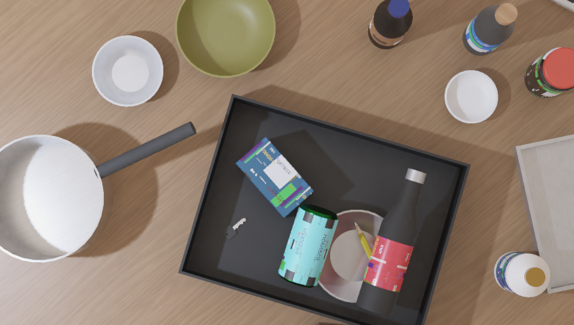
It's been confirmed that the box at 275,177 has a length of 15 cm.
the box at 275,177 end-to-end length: 15 cm.
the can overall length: 17 cm.
